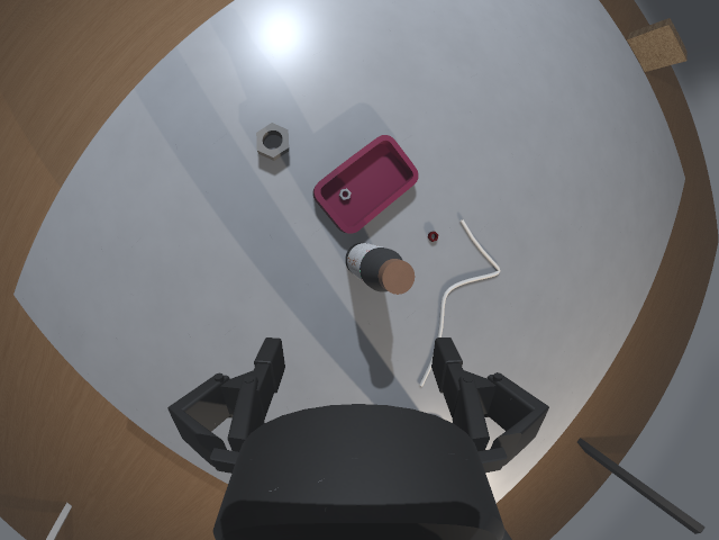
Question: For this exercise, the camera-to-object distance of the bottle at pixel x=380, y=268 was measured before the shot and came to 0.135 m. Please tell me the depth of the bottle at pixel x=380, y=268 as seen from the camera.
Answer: 0.135 m.

